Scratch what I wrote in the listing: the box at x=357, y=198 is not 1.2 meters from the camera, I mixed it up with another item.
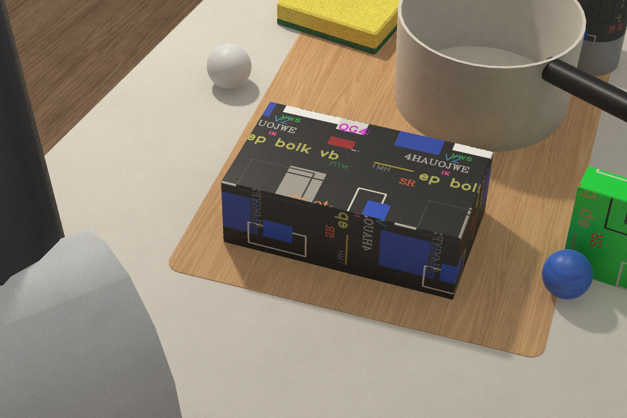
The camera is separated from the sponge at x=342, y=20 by 1.242 meters.
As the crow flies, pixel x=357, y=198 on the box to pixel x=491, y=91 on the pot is 0.185 meters.
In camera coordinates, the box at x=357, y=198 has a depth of 0.983 meters.
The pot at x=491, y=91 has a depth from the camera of 1.087 meters.
